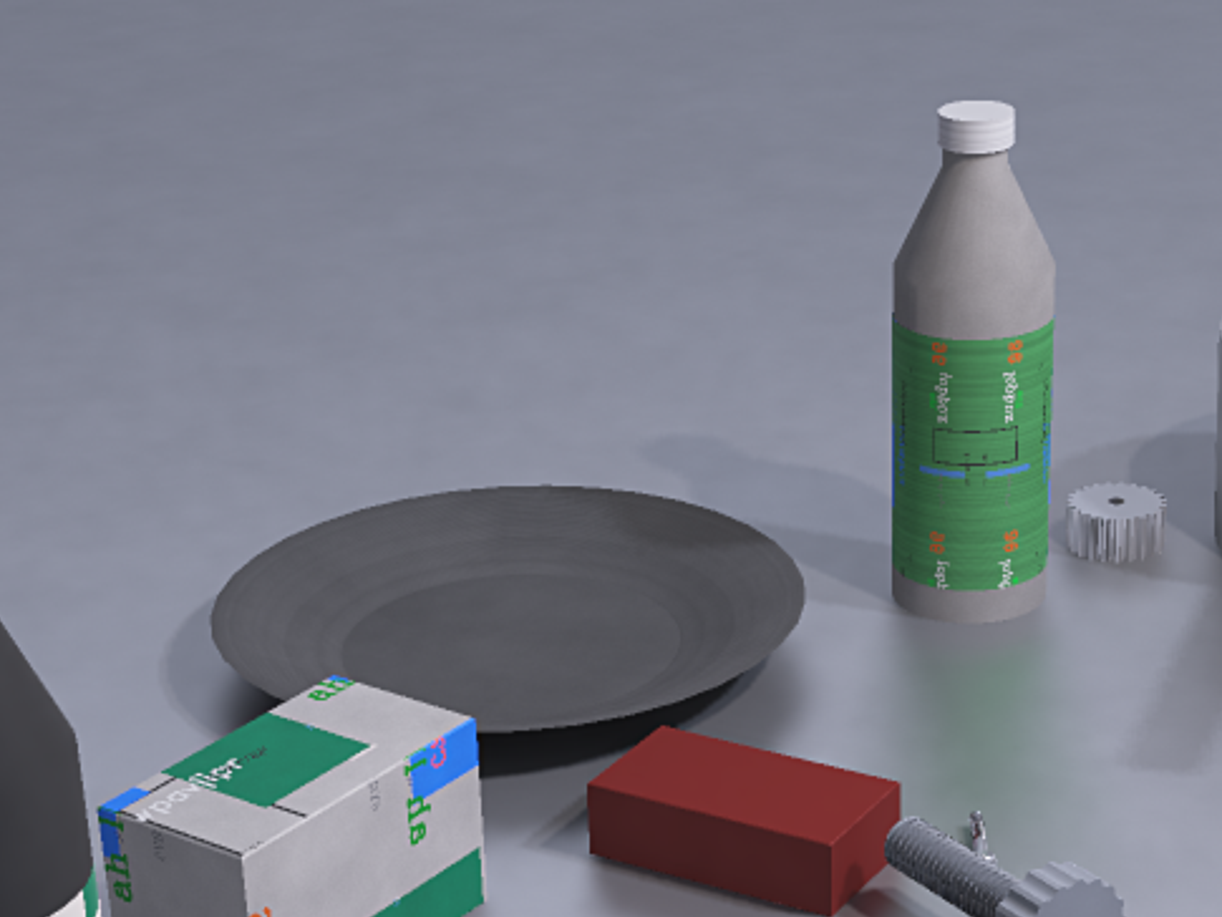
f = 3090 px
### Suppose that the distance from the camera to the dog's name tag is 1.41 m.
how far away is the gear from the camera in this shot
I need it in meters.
1.34 m

